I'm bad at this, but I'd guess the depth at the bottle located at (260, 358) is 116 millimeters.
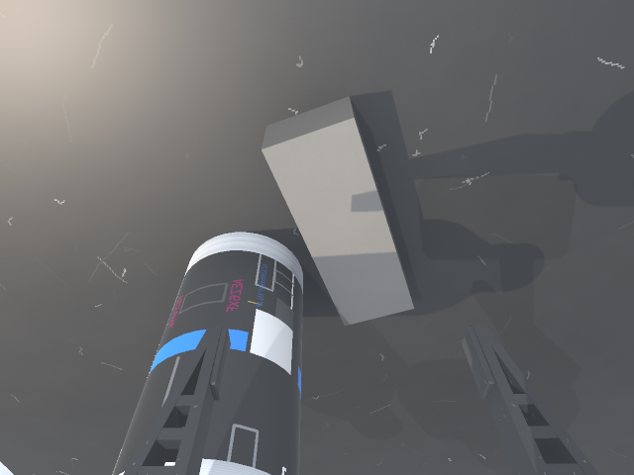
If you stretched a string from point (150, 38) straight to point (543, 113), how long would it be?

~161 millimeters

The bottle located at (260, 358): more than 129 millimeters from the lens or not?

yes

